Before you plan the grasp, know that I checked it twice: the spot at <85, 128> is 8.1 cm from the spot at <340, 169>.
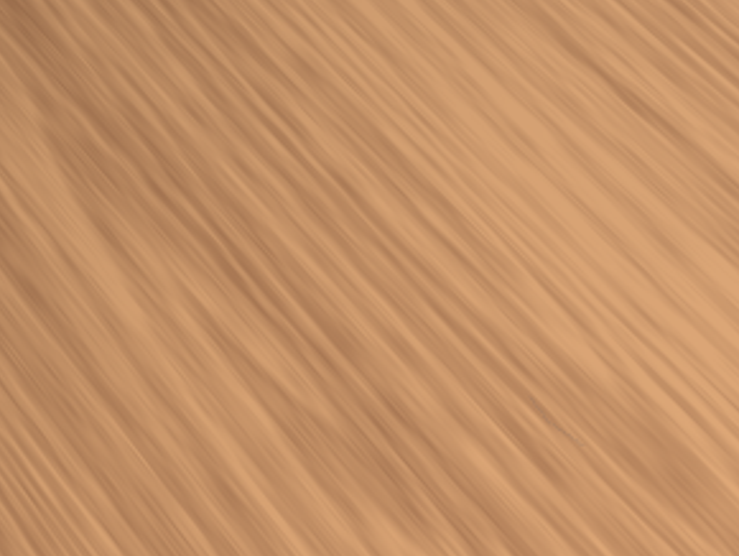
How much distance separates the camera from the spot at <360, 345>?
29.4 cm.

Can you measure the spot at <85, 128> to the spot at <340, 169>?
8.1 cm.

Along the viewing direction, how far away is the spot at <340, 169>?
31.1 cm.

